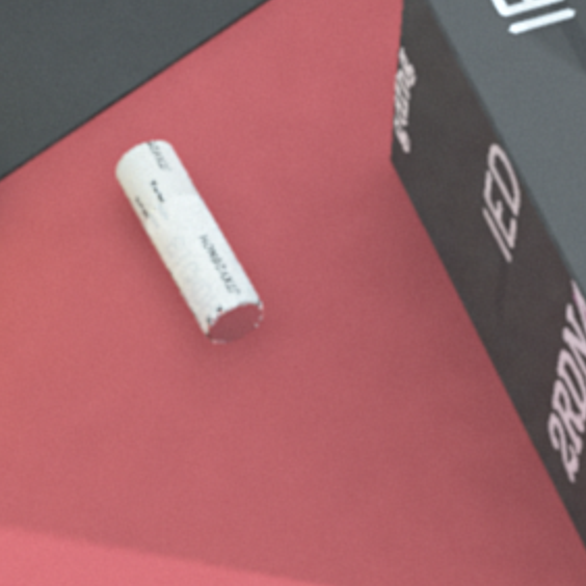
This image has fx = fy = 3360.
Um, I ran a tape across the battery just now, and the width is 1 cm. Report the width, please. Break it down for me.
Physical size = 1.0 cm (your figure)
There's nothing to calculate: the width is 1.0 cm.
